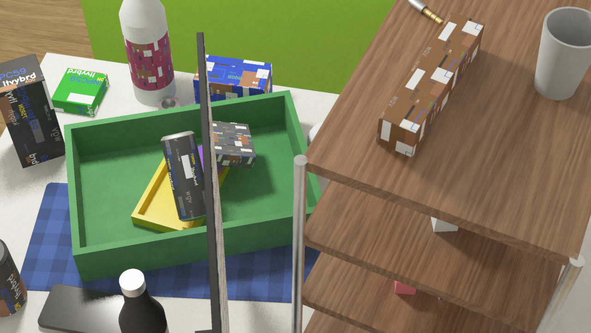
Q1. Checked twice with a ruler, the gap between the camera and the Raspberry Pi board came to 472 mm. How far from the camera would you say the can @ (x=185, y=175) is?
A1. ~1276 mm.

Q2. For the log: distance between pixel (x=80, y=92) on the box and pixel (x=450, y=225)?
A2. ~786 mm.

